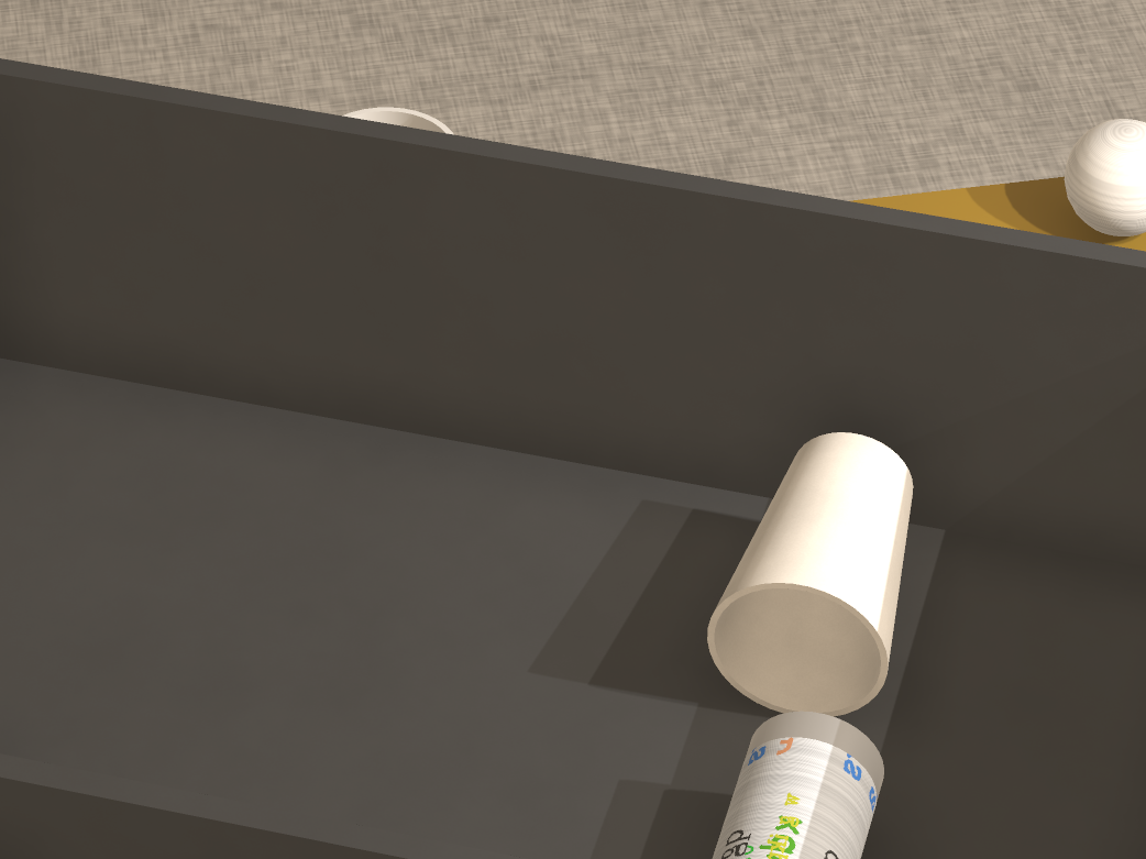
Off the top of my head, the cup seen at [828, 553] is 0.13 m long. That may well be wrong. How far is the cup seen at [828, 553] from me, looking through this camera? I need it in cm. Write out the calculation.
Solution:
Physical span ≈ 12.3 cm
Edges: (789, 711), (828, 434)
Span in the image = sqrt((828 - 789)^2 + (711 - 434)^2) = 280 px
Focal length ≈ 3900 px
Depth = focal length * physical span / span in the image = 3900 * 12.3 / 280 = 171.3 cm
